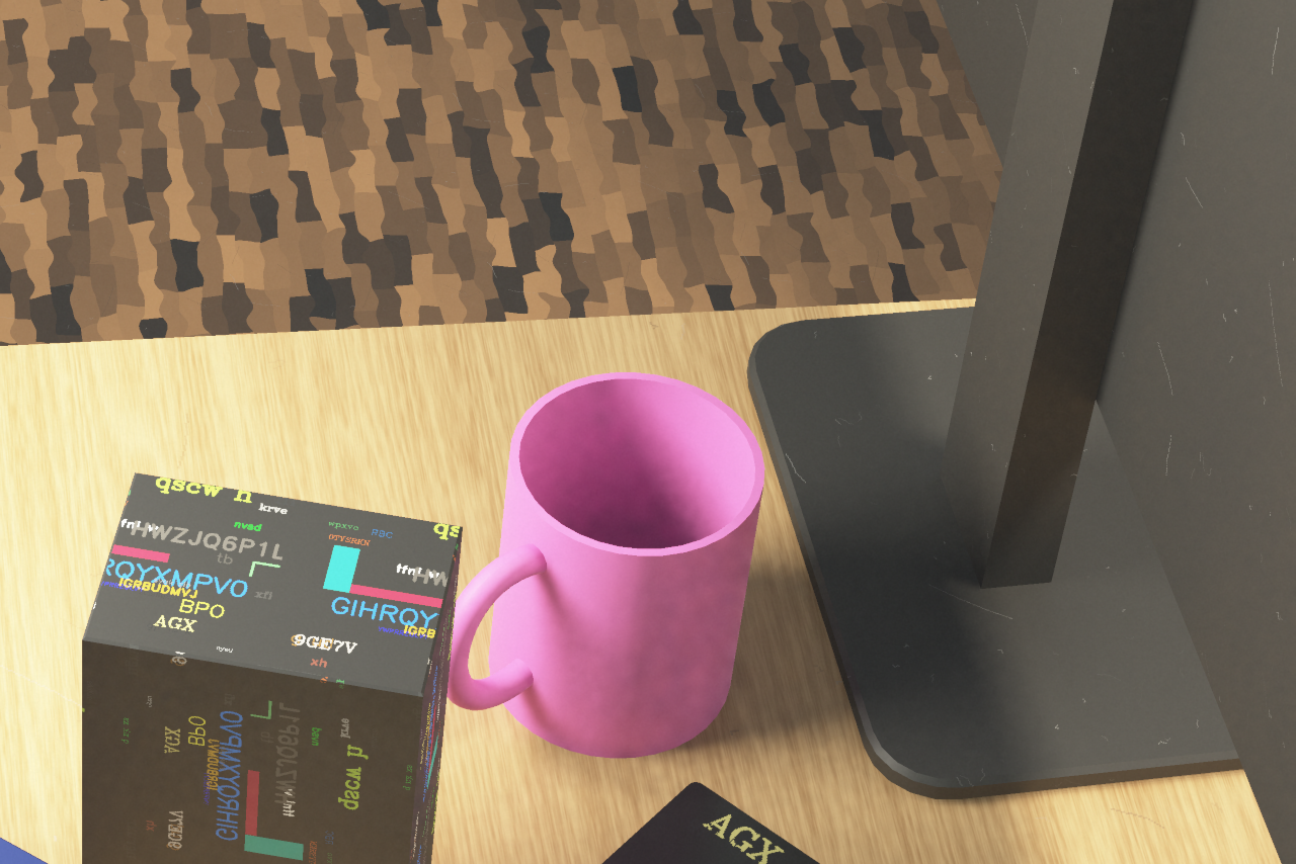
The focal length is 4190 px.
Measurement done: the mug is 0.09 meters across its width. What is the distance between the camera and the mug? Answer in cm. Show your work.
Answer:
Physical size = 9.0 cm, as given
Edge pixels: (500, 544), (747, 585)
Apparent size = sqrt((747 - 500)^2 + (585 - 544)^2) = 250 px
Depth = focal length * physical size / apparent size = 4190 * 9.0 / 250 = 150.8 cm
